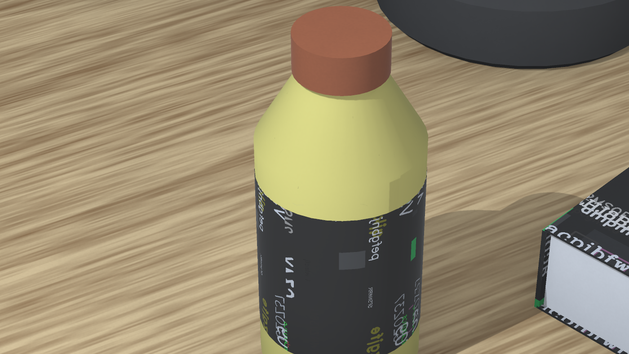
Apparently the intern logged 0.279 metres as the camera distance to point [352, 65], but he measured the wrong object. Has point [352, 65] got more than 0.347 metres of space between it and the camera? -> Yes
